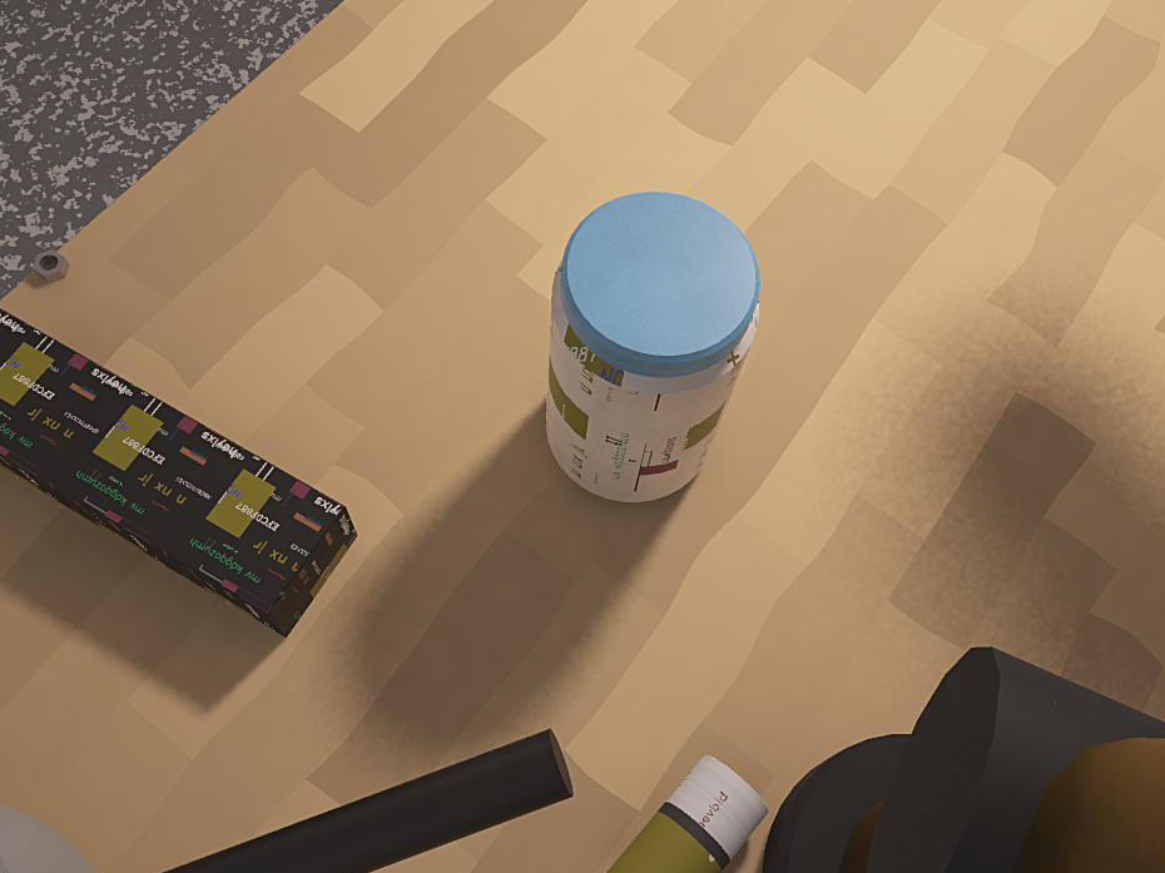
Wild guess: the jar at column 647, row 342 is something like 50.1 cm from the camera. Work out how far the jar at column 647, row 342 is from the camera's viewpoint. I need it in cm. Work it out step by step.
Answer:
Real span ≈ 7.1 cm
Edge pixels: (550, 342), (747, 351)
Span in pixels = sqrt((747 - 550)^2 + (351 - 342)^2) = 197 px
Focal length ≈ 1150 px
Depth = focal length * real span / span in pixels = 1150 * 7.1 / 197 = 41.4 cm
